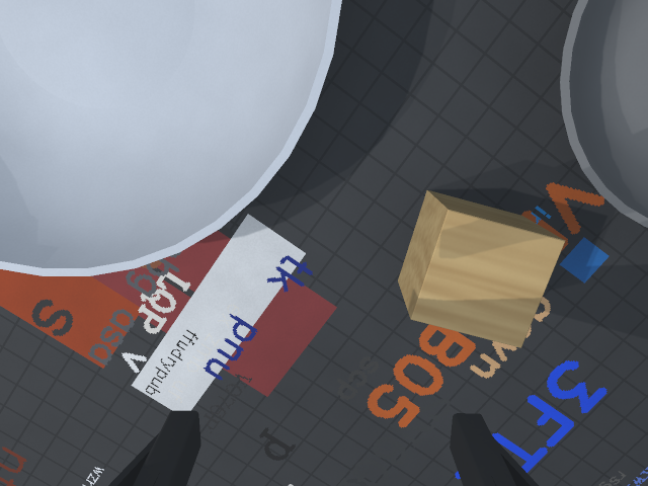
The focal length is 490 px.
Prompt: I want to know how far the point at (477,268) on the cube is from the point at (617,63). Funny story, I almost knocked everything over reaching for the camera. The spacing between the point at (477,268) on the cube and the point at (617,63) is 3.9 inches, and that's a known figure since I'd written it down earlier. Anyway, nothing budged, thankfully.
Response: According to the information above, 3.9 inches.

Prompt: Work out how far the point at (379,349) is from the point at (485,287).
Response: Straight line: 2.8 inches.

